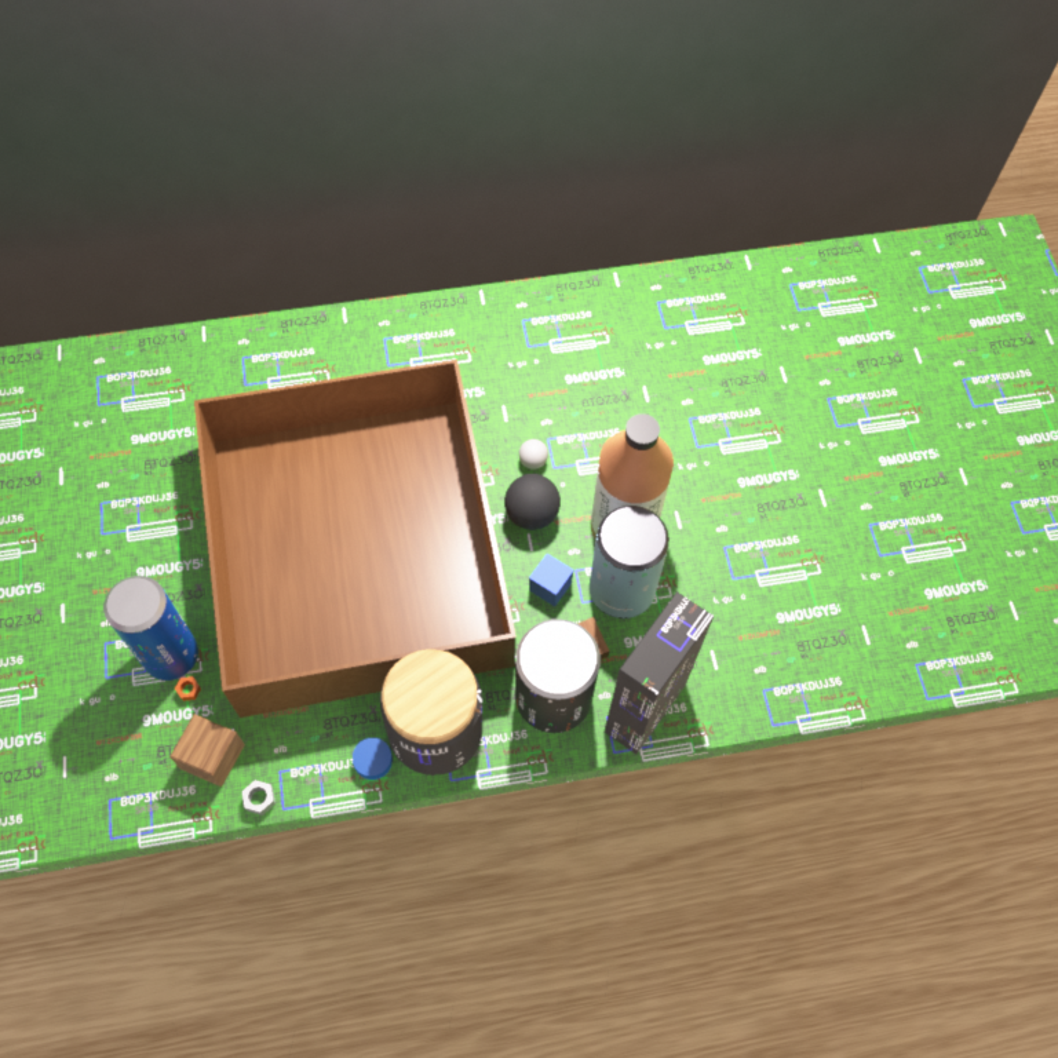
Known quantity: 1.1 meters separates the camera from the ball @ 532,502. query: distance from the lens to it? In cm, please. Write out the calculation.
Distance ≈ 110.0 cm (as stated)
There's nothing to calculate: the depth is 110.0 cm.
